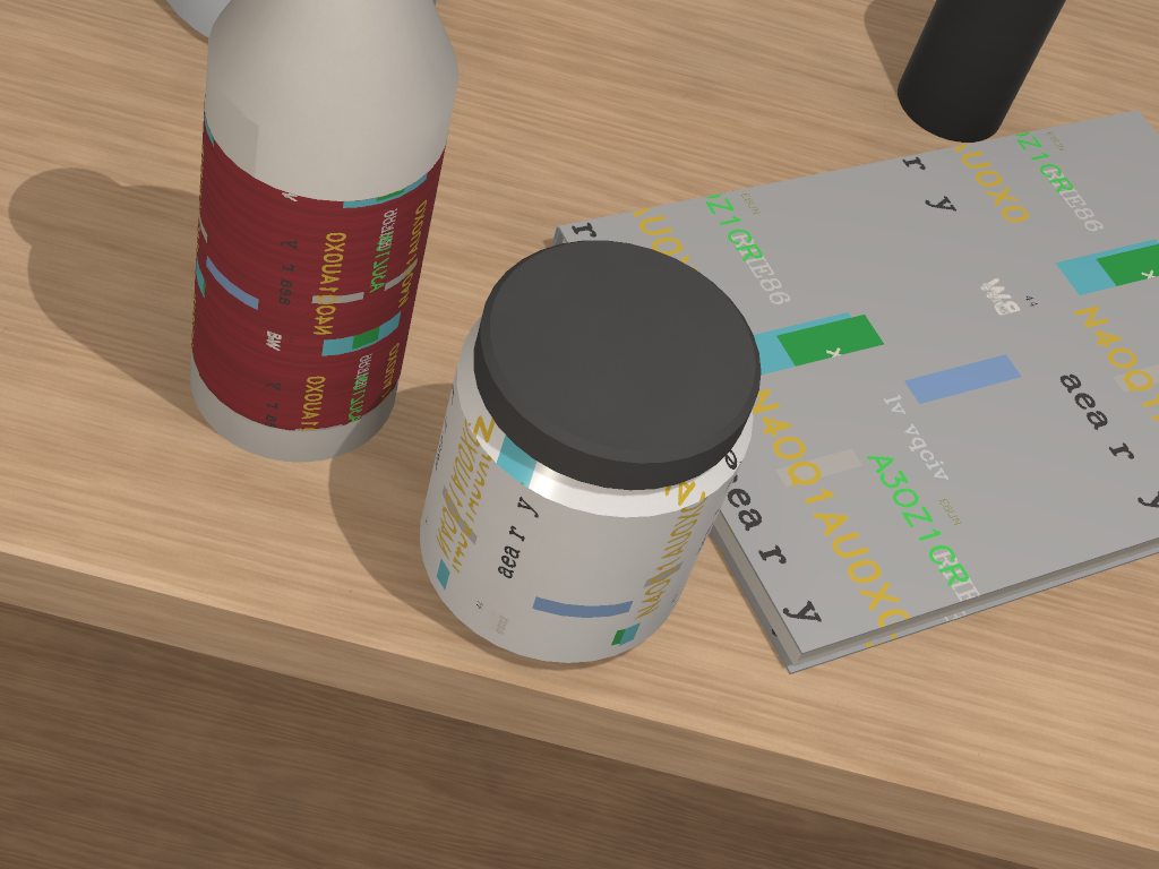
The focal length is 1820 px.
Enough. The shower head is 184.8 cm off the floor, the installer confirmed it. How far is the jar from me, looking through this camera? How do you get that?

True span ≈ 7.3 cm
Edges: (445, 417), (728, 487)
Span in the image = √((728 − 445)² + (487 − 417)²) = 292 px
Depth = focal length × true span ÷ span in the image = 1820 × 7.3 ÷ 292 = 45.5 cm
